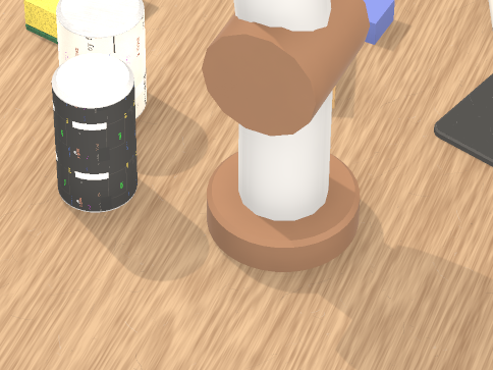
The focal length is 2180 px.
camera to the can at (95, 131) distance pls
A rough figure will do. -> 173 cm
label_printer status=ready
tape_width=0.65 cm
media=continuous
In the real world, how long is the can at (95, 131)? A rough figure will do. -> 13 cm
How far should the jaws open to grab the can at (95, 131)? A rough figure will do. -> 6 cm
